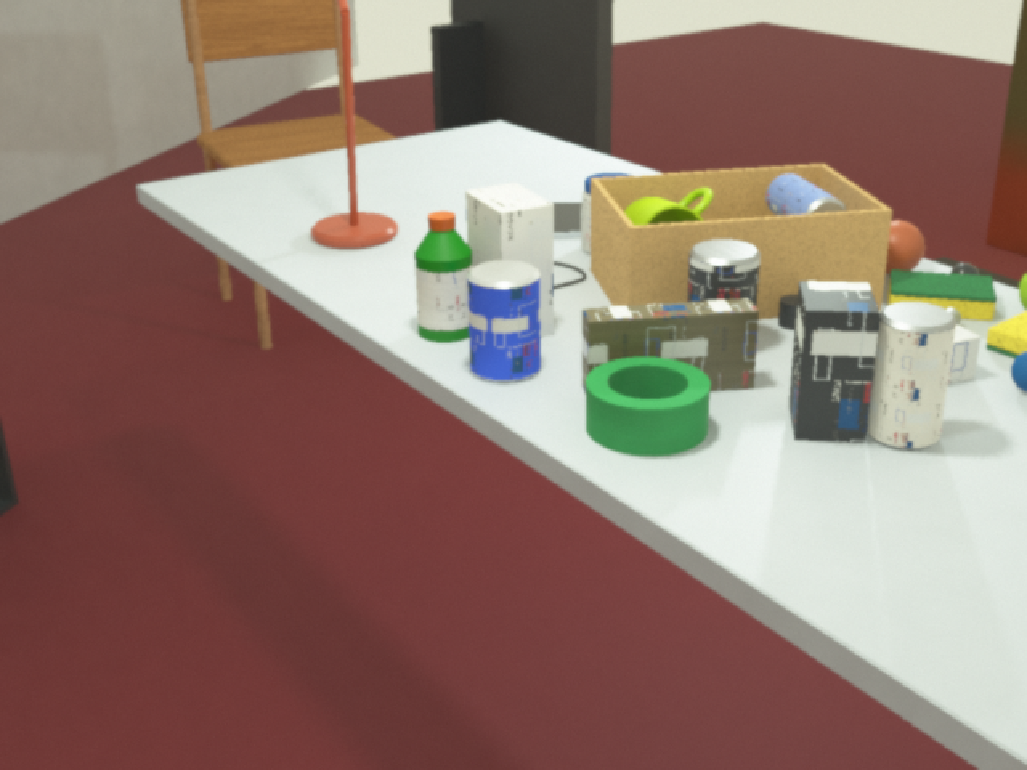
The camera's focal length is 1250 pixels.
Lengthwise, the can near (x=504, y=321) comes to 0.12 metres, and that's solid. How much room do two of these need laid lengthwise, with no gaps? 0.24 metres
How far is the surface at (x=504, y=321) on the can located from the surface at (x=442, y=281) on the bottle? 0.13 metres
